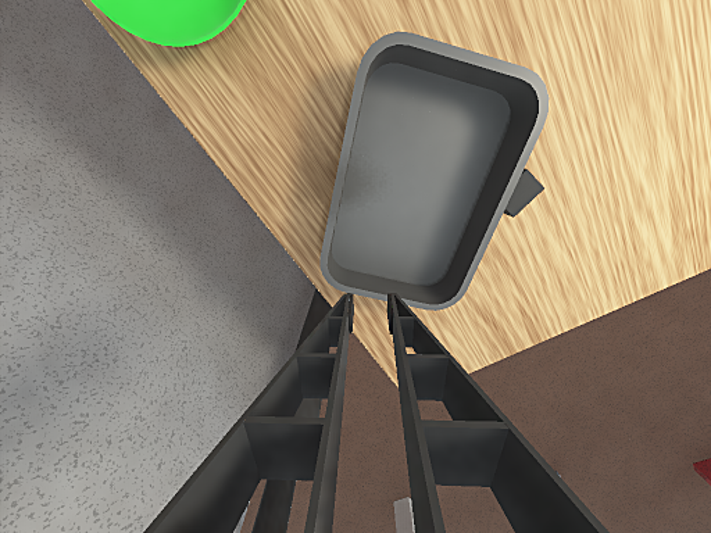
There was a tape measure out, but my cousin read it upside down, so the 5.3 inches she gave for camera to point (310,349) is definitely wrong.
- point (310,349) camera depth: 3.9 inches
